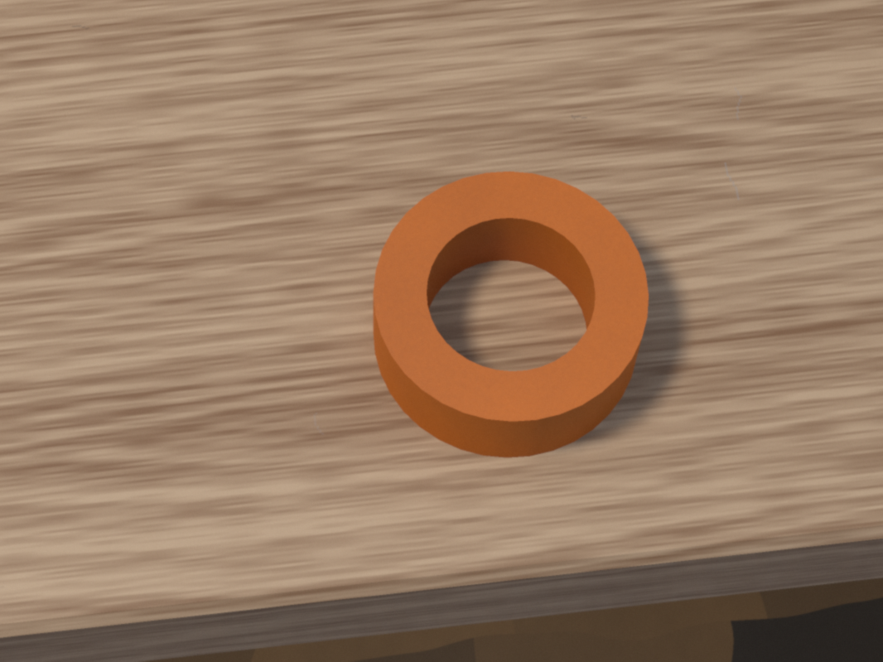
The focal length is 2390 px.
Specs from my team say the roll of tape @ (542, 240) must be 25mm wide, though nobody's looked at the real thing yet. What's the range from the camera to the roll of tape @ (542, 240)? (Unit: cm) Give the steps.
Actual size ≈ 5.1 cm
Opposite edges: (375, 279), (638, 348)
Size in pixels = √((638 - 375)² + (348 - 279)²) = 272 px
Depth = focal length × actual size / size in pixels = 2390 × 5.1 / 272 = 44.8 cm
